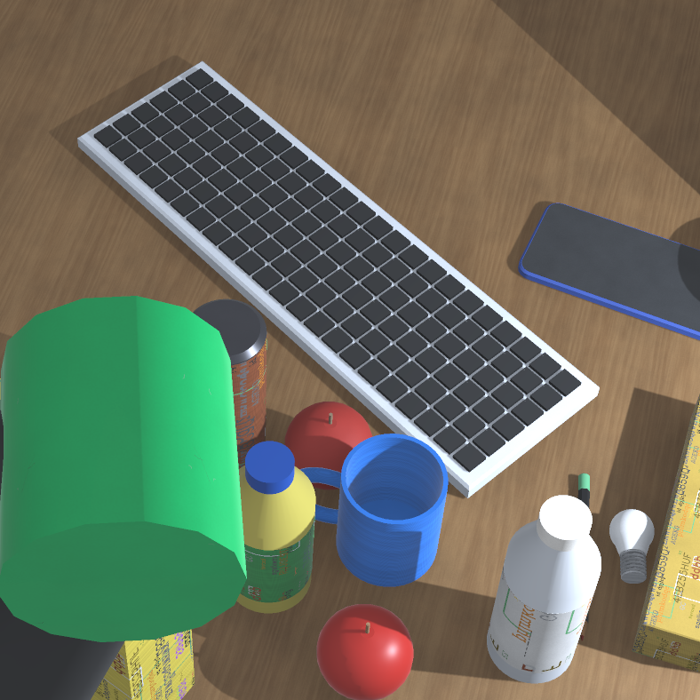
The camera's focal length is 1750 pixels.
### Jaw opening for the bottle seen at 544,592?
0.054 m

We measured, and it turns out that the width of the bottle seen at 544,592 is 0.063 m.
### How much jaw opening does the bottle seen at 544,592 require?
0.063 m

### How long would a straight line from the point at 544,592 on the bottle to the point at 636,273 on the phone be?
0.419 m

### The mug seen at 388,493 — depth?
1.386 m

